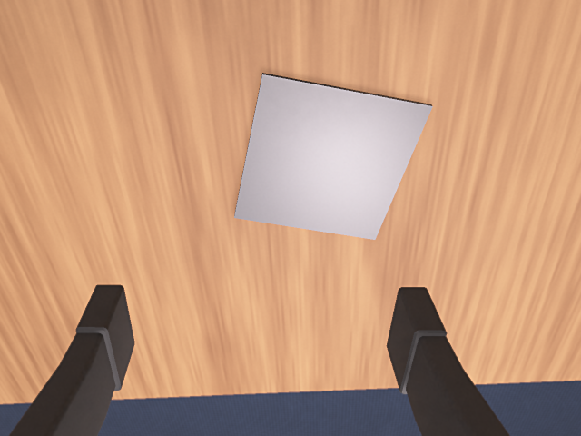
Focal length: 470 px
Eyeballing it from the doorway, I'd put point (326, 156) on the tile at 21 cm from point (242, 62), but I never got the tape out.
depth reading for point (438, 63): 19 cm.
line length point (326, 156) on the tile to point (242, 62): 6 cm.
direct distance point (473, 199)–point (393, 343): 12 cm.
